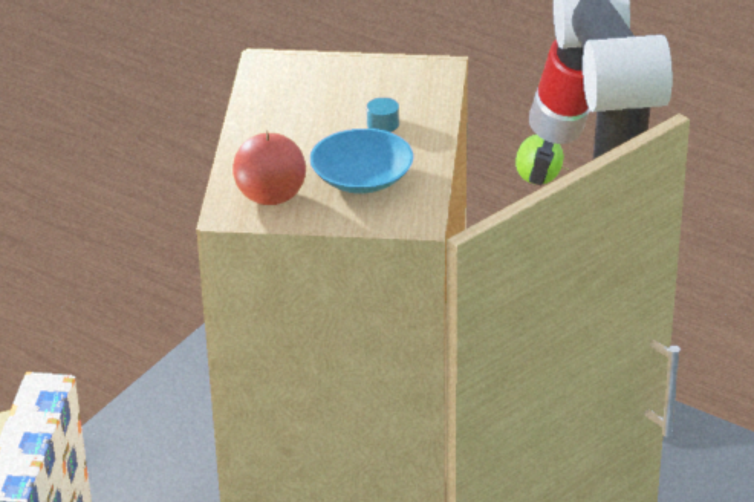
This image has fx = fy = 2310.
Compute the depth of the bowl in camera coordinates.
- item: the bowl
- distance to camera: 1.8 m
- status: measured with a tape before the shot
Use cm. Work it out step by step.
Distance from the camera ~ 180.0 cm (given)
There's nothing to calculate: the depth is 180.0 cm.
